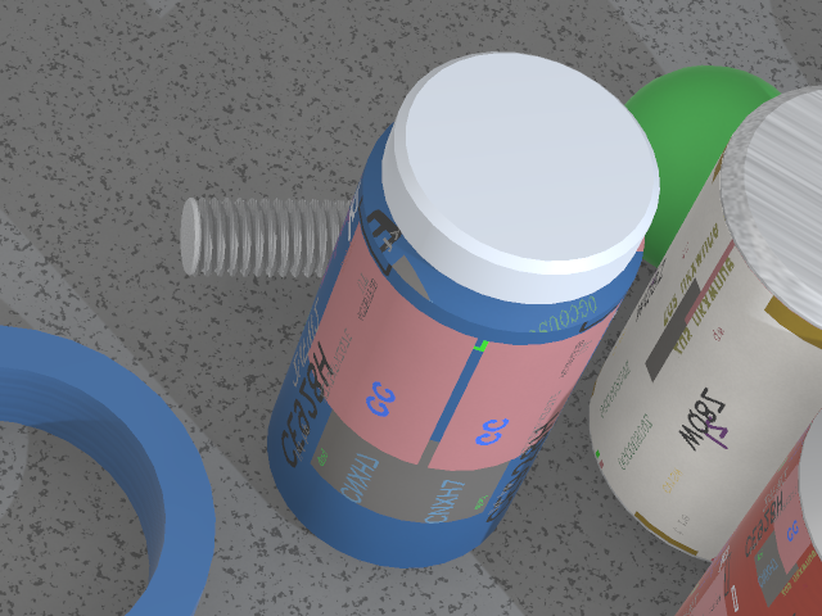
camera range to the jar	542 mm
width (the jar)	61 mm
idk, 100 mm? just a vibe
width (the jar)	61 mm
